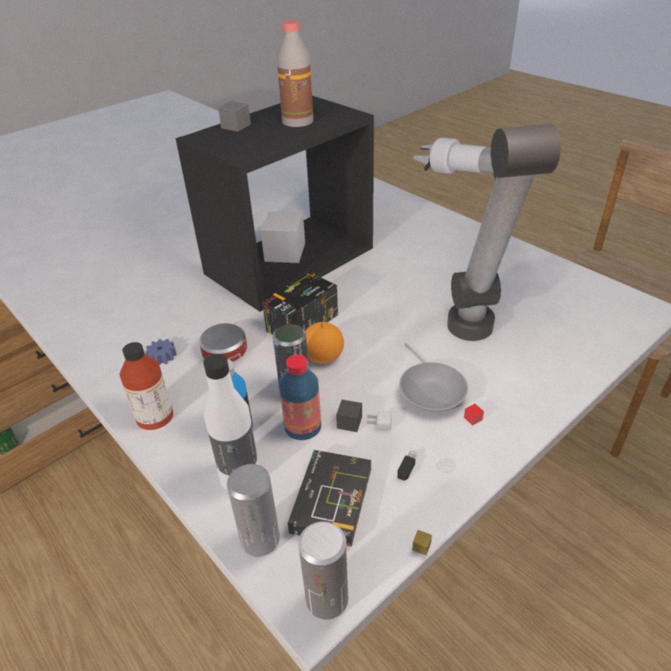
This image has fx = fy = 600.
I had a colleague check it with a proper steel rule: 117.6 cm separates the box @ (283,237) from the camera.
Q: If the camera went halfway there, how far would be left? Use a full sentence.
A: That comes to 58.8 cm.
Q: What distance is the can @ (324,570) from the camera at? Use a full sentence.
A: The can @ (324,570) is at a depth of 59.6 cm.
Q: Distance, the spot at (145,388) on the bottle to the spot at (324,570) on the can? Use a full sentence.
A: Taking depth into account, the spot at (145,388) on the bottle and the spot at (324,570) on the can are 39 cm apart.
